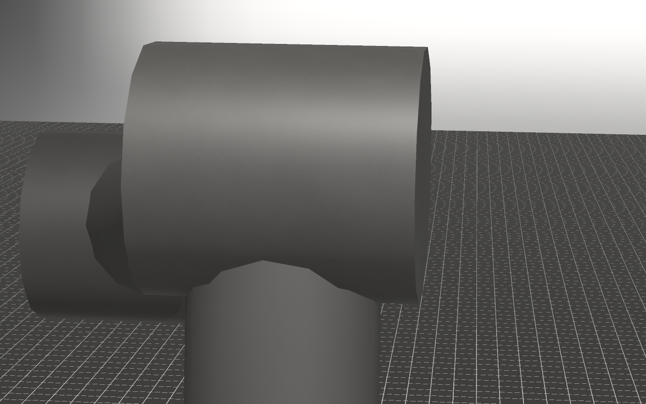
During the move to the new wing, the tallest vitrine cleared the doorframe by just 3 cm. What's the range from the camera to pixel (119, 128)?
480.1 cm
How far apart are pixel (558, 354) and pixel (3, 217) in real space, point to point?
136.9 cm
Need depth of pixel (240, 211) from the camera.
68 cm
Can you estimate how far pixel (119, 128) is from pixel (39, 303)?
387.3 cm
